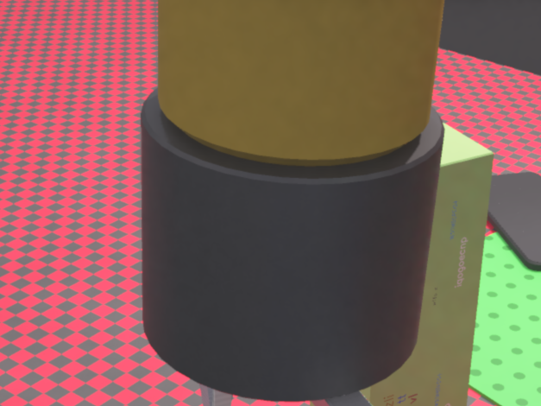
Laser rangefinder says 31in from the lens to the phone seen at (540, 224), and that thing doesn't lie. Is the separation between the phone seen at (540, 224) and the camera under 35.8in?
yes
